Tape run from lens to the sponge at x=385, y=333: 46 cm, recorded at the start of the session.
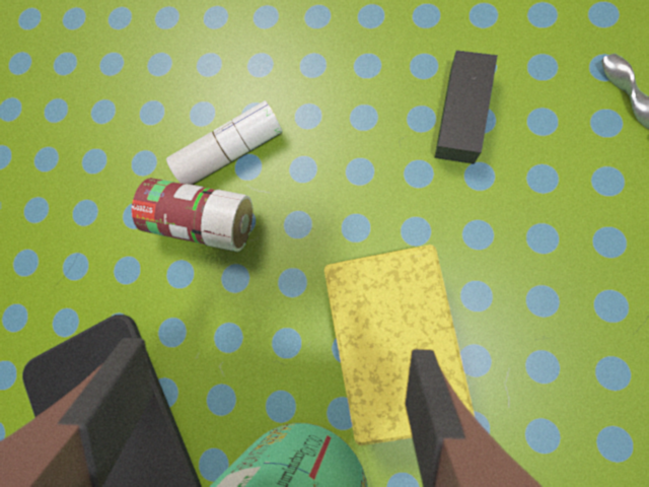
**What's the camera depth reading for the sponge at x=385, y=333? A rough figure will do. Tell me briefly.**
The stated value is 46 cm.

